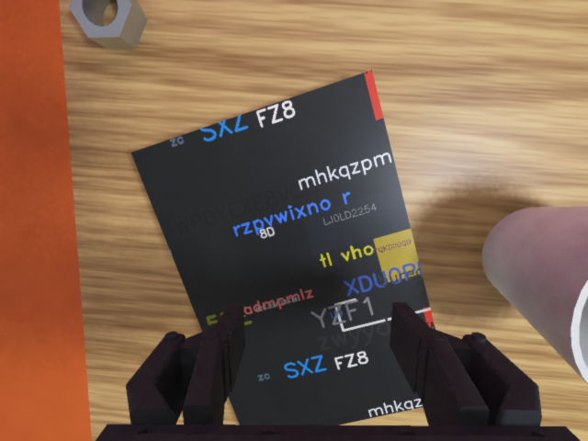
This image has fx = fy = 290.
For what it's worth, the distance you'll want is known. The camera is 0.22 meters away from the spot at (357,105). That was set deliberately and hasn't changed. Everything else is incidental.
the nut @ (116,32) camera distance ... 0.221 meters.
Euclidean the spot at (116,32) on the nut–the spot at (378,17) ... 0.203 meters.
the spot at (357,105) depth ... 0.22 meters.
